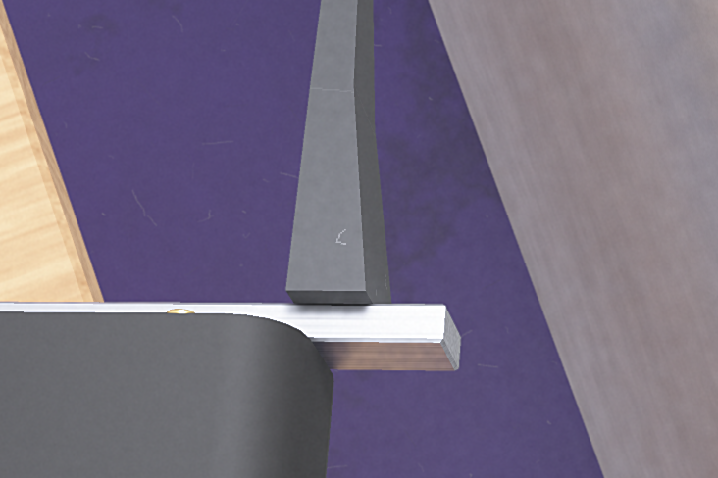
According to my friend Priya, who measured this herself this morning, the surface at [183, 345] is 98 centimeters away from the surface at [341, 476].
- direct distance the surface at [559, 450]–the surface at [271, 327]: 98 centimeters
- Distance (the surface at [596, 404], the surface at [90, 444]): 87 centimeters
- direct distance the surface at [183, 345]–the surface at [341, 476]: 98 centimeters
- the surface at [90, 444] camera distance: 39 centimeters
